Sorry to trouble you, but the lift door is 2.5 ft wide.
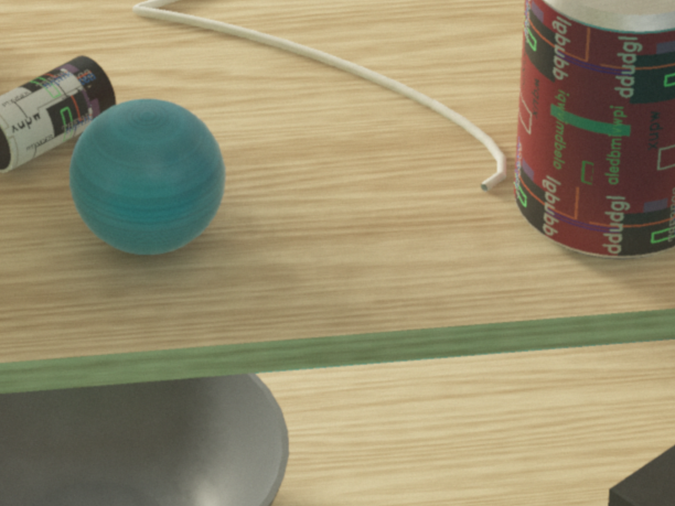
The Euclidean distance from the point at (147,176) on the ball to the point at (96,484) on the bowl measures 1 ft.
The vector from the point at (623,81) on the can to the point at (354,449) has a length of 1.2 ft.
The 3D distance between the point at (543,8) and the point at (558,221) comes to 0.3 ft.
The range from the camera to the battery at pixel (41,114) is 5.5 ft.
